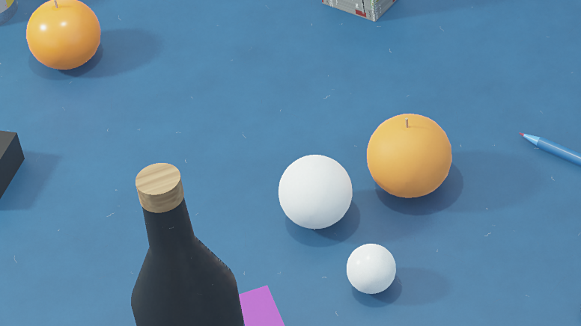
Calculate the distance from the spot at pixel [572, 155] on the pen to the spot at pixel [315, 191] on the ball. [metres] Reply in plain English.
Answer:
My estimate is 0.25 m.
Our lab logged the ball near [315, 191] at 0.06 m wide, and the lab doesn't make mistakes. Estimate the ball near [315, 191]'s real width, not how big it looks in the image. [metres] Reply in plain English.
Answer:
You said it's 0.06 m.
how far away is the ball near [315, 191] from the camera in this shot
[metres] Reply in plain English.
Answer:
The camera is 1.22 m from the ball near [315, 191].
